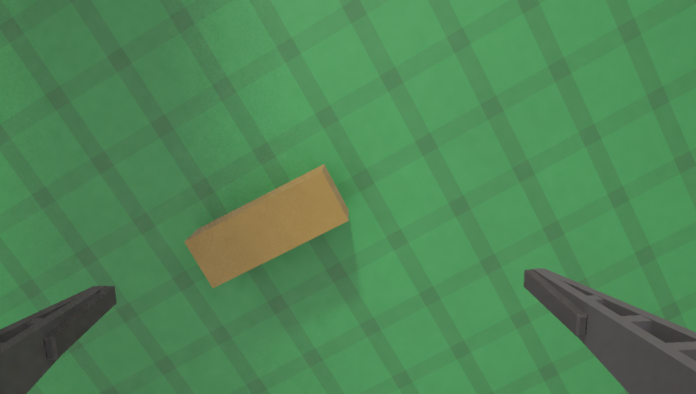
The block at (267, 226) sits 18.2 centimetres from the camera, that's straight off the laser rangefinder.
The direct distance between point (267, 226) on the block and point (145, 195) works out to 5.6 centimetres.
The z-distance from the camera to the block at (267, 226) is 18.2 centimetres.
